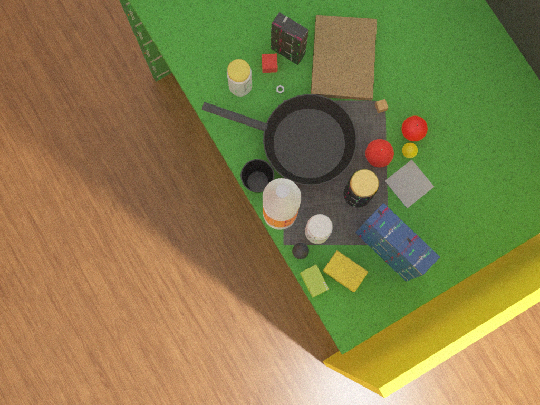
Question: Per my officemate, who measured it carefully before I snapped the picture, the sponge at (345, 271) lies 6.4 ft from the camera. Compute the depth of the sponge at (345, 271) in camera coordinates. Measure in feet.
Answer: 6.4

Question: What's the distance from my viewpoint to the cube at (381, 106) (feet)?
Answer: 6.7

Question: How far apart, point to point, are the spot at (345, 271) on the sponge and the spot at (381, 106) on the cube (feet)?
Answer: 1.4

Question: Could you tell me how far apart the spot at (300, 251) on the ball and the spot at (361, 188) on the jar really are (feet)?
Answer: 0.7

